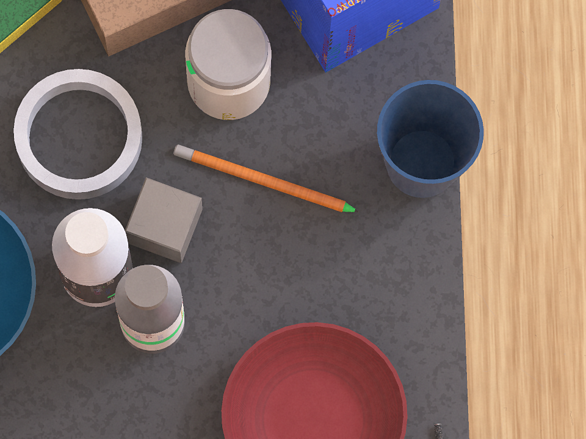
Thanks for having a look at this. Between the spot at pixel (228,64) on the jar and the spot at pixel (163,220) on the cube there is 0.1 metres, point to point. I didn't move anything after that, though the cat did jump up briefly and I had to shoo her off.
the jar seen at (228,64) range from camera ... 1.63 metres.
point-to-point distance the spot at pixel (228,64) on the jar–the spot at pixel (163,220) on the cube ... 0.1 metres.
